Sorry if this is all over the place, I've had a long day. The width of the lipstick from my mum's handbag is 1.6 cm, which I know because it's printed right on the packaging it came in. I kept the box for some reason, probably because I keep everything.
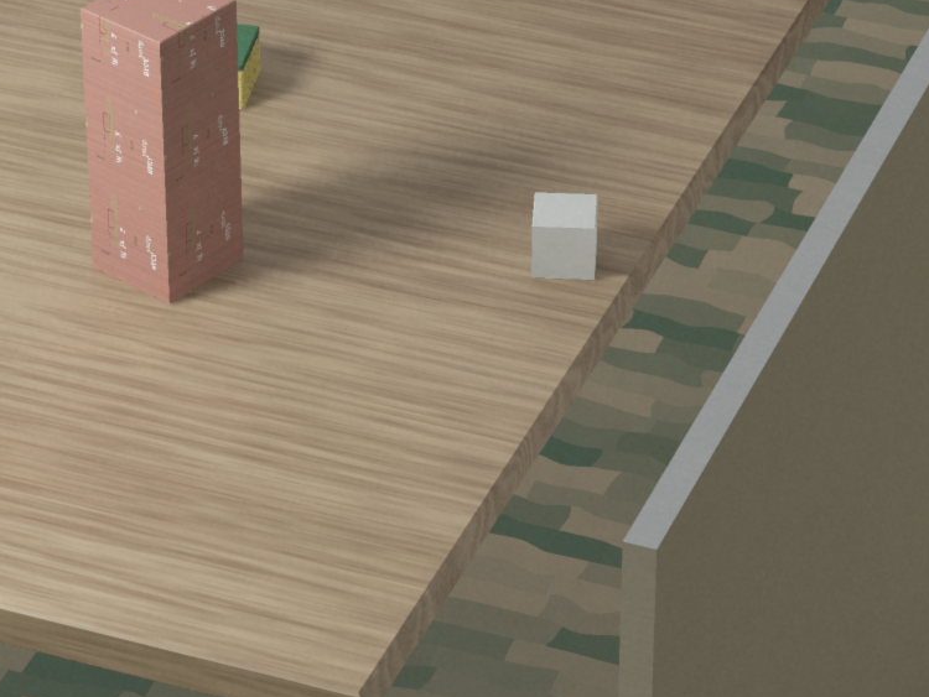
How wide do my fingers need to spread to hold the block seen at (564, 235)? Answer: 4 cm
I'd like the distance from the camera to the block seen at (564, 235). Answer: 298 cm
